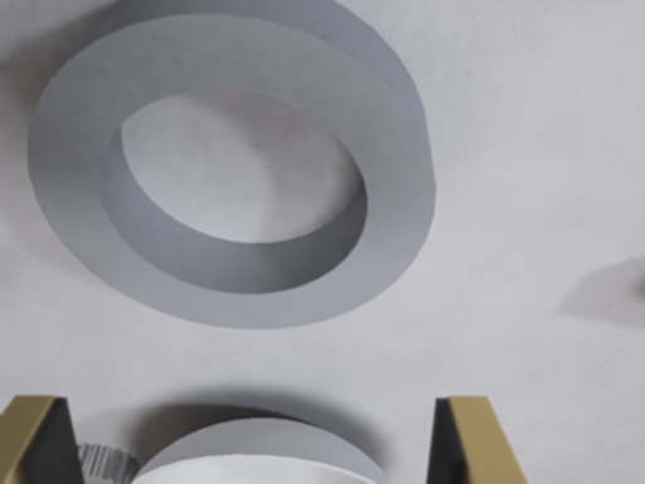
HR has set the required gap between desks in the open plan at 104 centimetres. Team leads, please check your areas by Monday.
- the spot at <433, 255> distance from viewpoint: 22 centimetres
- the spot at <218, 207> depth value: 21 centimetres
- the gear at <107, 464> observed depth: 33 centimetres
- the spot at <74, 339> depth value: 27 centimetres
